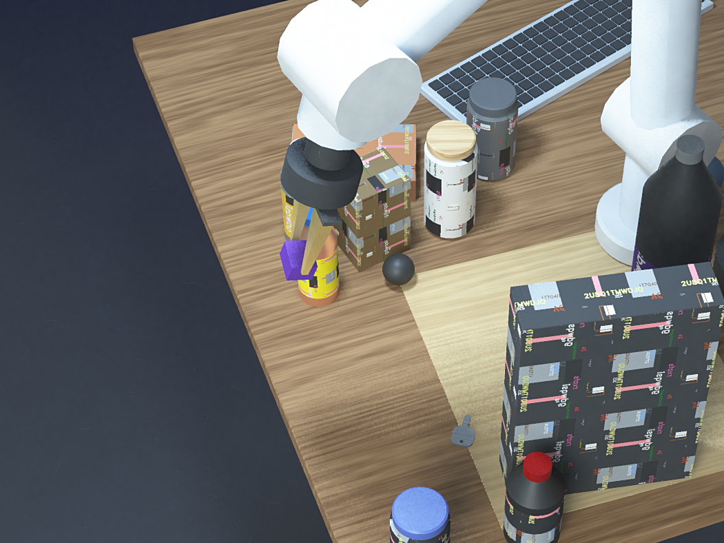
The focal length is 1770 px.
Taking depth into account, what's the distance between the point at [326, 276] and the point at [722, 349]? 0.5 m
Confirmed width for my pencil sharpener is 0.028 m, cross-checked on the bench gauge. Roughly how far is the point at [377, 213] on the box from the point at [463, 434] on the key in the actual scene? 0.3 m
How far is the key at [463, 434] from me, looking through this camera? 2 m
